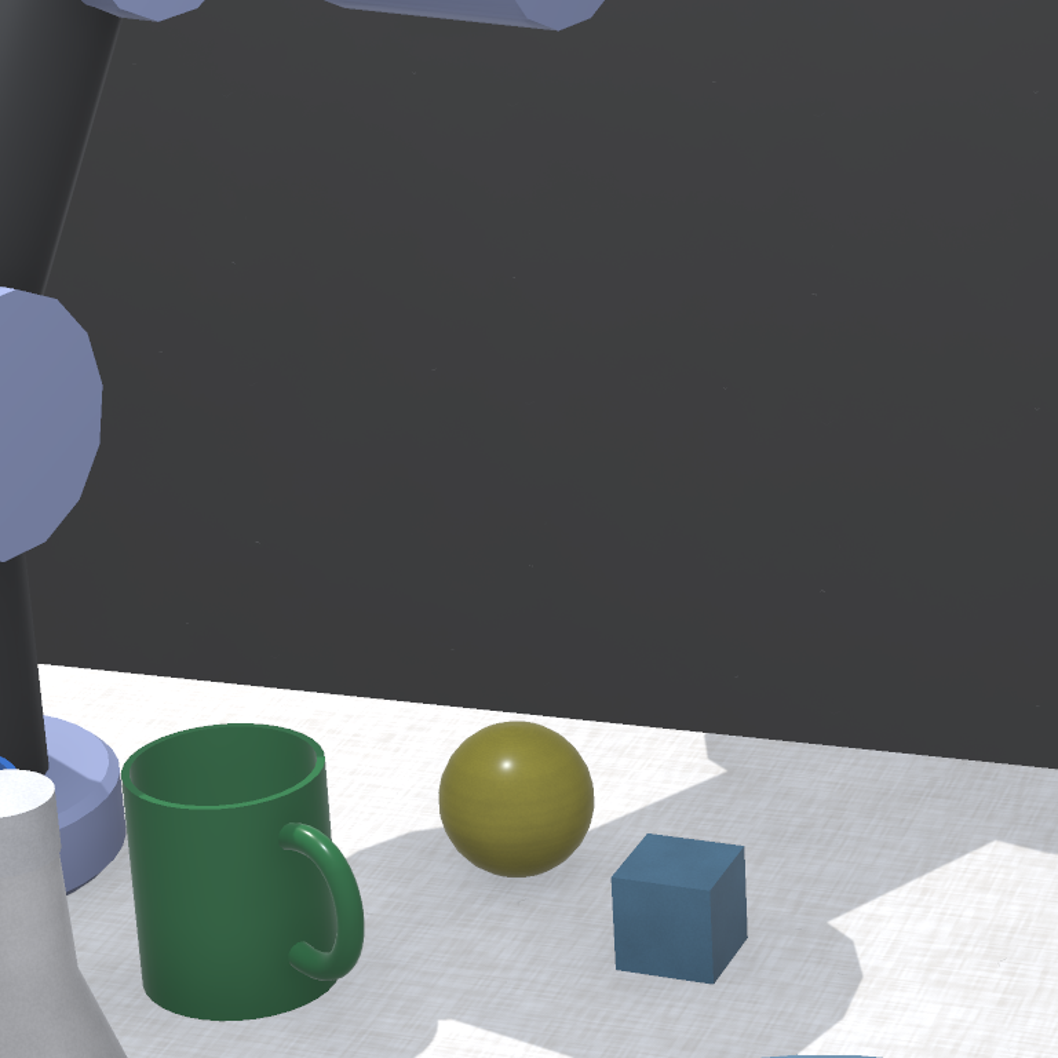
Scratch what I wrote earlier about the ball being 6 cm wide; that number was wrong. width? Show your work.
Depth ≈ 137.3 cm
Edges: (447, 764), (586, 834)
Span in pixels = √((586 - 447)² + (834 - 764)²) = 156 px
Focal length ≈ 3620 px
Actual span = depth · span in pixels / focal length = 137.3 · 156 / 3620 = 5.9 cm
